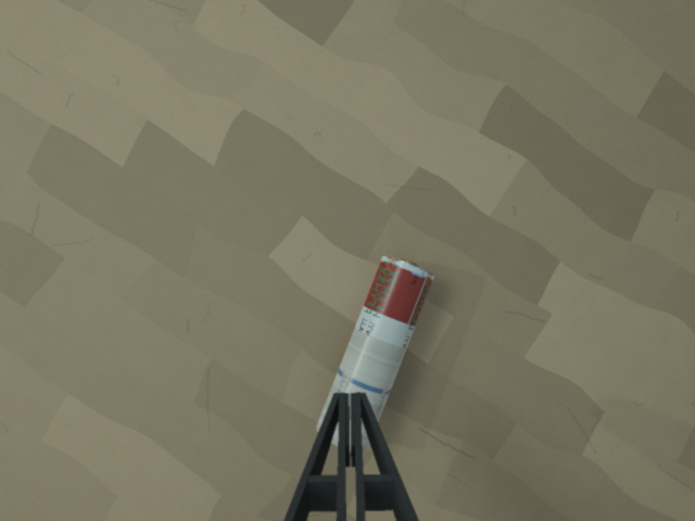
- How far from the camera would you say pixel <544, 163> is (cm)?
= 18.9
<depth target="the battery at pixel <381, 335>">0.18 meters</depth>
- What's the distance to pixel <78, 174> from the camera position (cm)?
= 20.3
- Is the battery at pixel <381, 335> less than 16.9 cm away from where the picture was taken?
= No.
